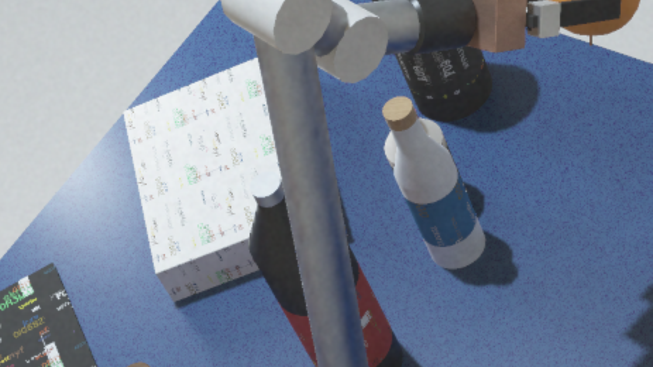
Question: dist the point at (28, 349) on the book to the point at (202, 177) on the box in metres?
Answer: 0.28 m.

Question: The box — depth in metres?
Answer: 2.27 m.

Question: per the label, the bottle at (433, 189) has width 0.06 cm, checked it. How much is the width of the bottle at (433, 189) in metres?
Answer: That 0.06 cm doesn't fit this picture. I'd estimate 0.06 m.

